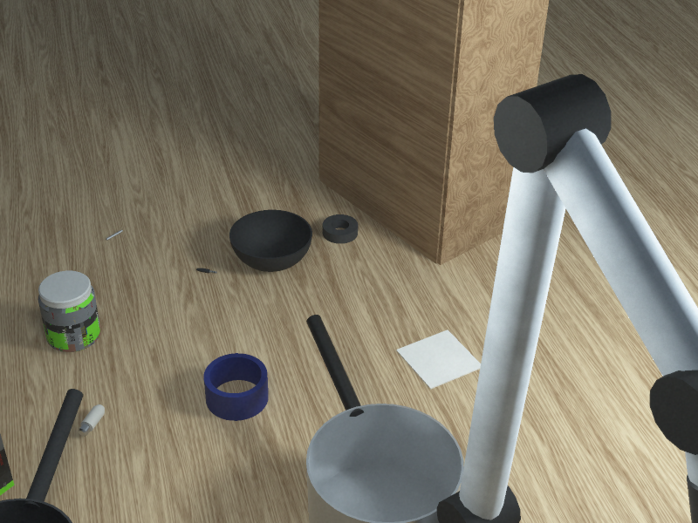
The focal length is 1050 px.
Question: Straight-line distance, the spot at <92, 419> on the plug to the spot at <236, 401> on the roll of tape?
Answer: 21 centimeters

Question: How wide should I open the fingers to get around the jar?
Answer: 8 centimeters

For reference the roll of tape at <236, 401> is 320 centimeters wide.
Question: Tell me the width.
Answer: It looks closer to 9 centimeters, so I'd double-check that 320 centimeters.

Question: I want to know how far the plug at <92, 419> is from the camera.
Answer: 151 centimeters

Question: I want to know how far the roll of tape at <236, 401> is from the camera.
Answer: 151 centimeters

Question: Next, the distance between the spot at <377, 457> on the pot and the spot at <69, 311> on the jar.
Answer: 52 centimeters

